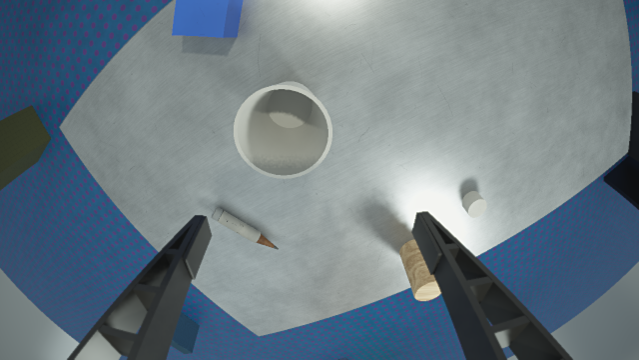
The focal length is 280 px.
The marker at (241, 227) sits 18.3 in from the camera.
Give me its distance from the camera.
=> The camera is 18.3 in from the marker at (241, 227).
